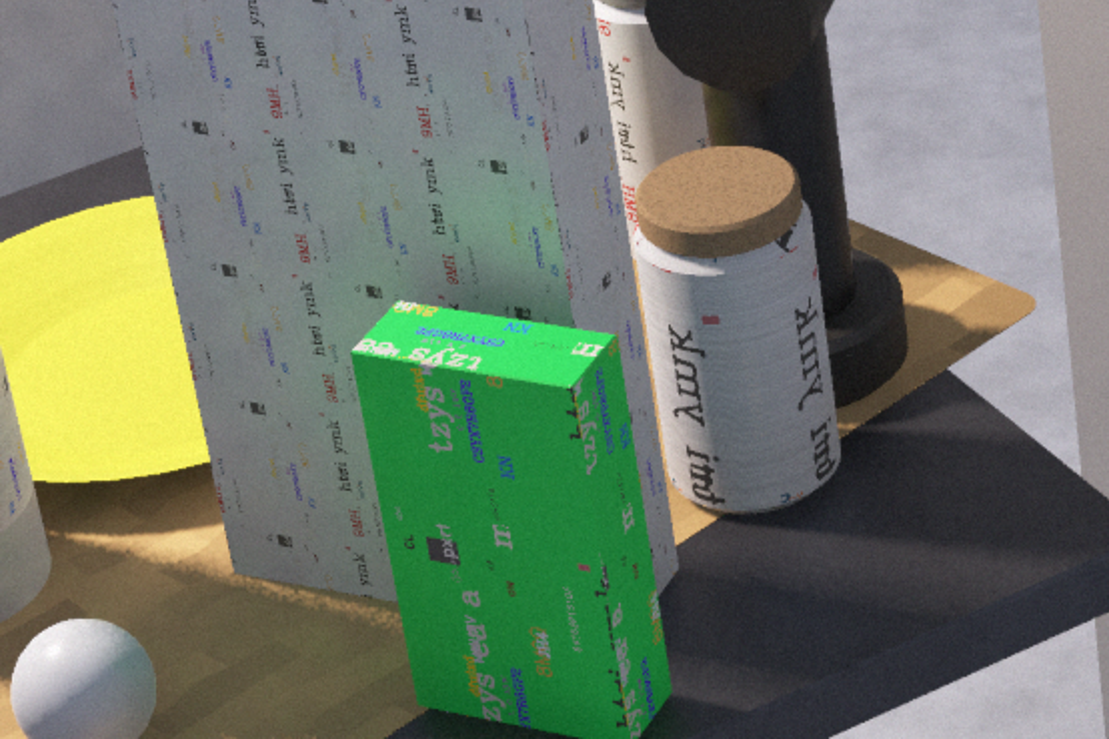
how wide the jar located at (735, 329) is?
around 0.07 metres
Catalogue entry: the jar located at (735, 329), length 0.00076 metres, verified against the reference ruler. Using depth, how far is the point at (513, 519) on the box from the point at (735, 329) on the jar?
around 0.16 metres
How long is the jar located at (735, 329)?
That 0.00076 metres doesn't fit this picture. I'd estimate 0.15 metres.
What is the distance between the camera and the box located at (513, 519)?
around 1.64 metres
